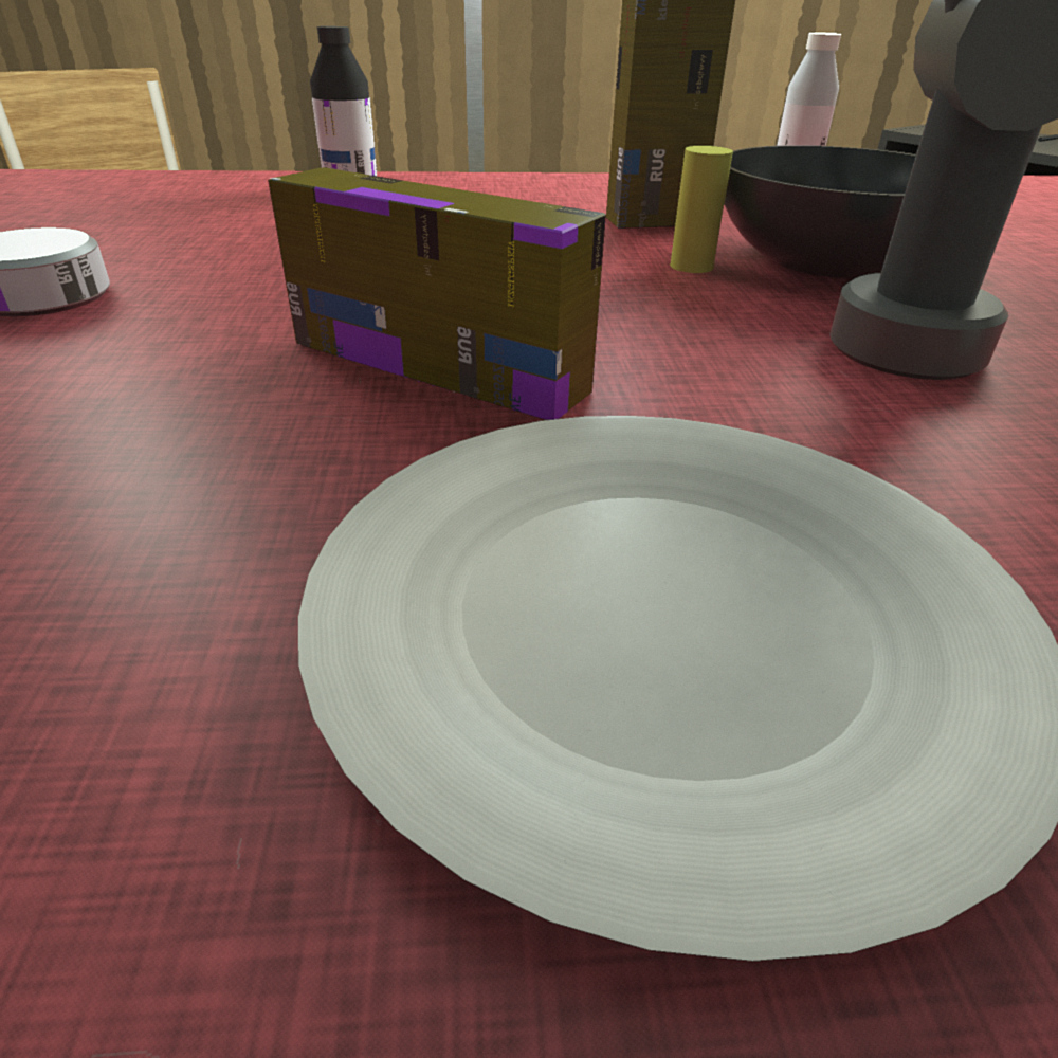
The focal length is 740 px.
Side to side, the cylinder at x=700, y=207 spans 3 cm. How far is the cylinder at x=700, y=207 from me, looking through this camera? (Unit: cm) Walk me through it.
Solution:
Actual size ≈ 3.0 cm (your figure)
Endpoints: (678, 205), (722, 212)
Size in the image = √((722 − 678)² + (212 − 205)²) = 45 px
Distance from the camera = focal length × actual size ÷ size in the image = 740 × 3.0 ÷ 45 = 49.3 cm
